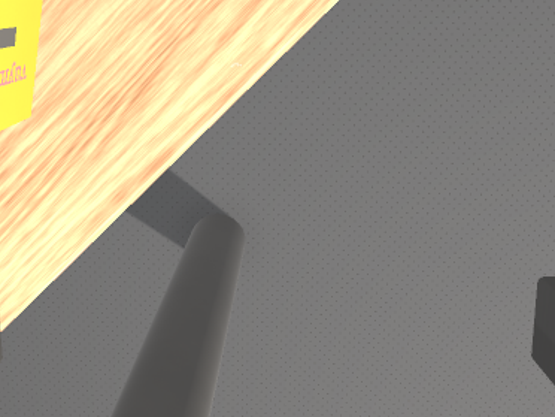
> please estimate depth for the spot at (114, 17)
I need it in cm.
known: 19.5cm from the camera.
Based on your figure, 19.5cm.
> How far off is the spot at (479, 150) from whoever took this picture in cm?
That's 97cm.
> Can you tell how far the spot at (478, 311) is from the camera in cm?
It's 103.2cm away.
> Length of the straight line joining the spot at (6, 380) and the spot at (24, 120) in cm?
I get 97.5cm.
